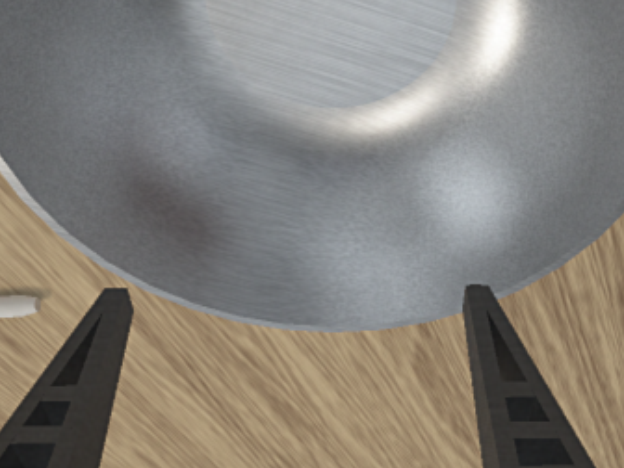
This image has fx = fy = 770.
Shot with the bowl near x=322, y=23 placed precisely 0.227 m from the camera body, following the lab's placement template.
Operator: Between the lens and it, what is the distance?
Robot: 0.227 m
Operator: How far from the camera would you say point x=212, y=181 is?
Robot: Approx. 0.252 m
